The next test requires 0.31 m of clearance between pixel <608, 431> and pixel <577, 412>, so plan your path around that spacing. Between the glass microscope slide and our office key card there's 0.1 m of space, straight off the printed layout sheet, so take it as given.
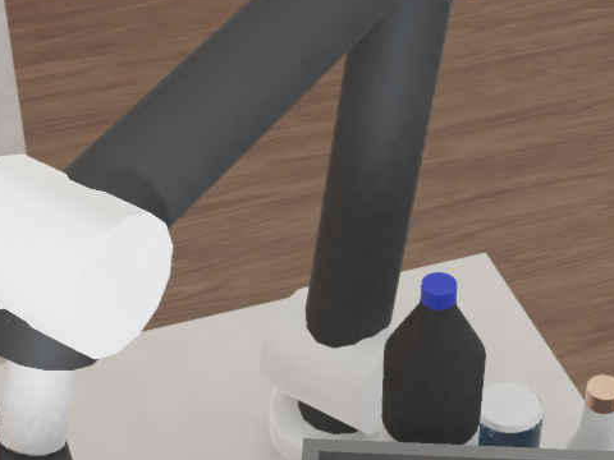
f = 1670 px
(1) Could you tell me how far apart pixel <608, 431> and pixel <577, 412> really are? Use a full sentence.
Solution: Going straight from pixel <608, 431> to pixel <577, 412> covers 0.29 m.
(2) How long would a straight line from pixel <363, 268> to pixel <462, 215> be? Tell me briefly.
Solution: Straight-line distance, pixel <363, 268> to pixel <462, 215>: 1.42 m.
